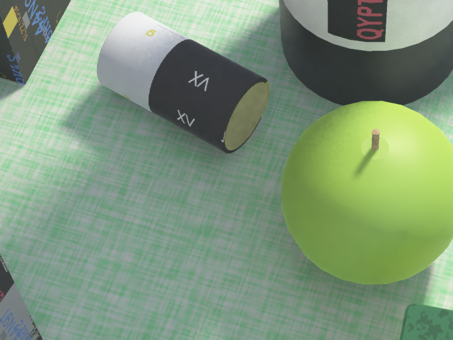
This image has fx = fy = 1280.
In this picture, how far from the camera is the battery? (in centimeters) Roughly 48.8 cm from the viewpoint.
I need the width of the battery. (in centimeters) Looks like 3.2 cm.
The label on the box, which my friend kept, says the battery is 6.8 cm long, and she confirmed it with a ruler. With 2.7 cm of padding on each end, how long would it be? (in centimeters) That comes to 12.2 cm.
